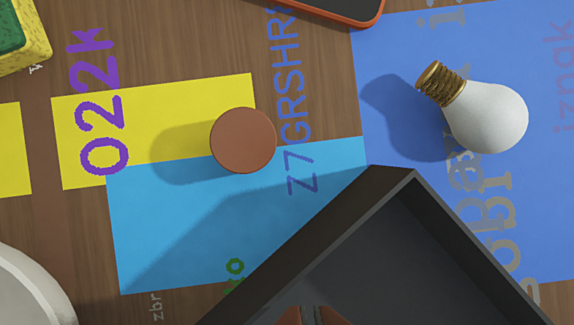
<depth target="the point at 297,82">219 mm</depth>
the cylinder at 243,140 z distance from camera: 186 mm
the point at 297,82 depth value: 219 mm
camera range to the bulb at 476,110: 191 mm
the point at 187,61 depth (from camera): 217 mm
